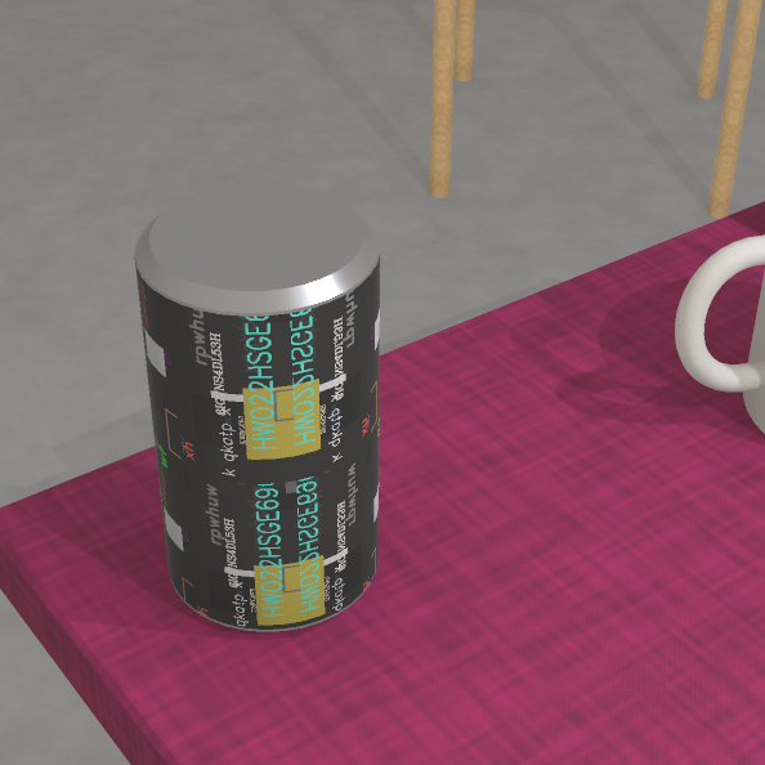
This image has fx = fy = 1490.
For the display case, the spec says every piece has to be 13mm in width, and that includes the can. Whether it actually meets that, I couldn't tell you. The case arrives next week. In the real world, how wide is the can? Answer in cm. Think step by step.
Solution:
Distance from the camera ≈ 42.2 cm
Edge pixels: (151, 407), (377, 407)
Size in the image = 377 - 151 = 226 px
Physical size = distance from the camera · size in the image / focal length = 42.2 · 226 / 1490 = 6.4 cm
